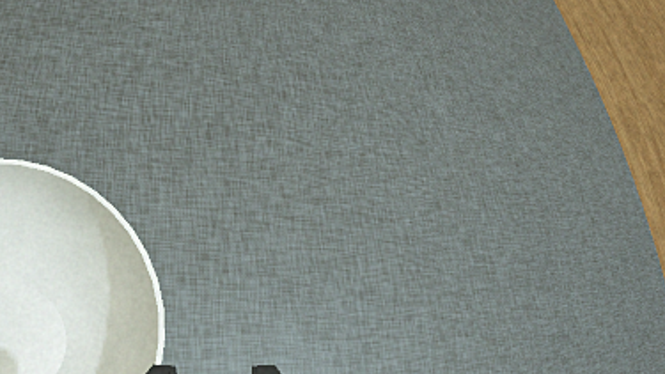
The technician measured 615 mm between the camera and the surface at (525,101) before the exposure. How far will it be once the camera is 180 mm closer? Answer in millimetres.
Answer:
435 mm
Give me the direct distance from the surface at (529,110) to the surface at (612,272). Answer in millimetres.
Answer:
around 217 mm
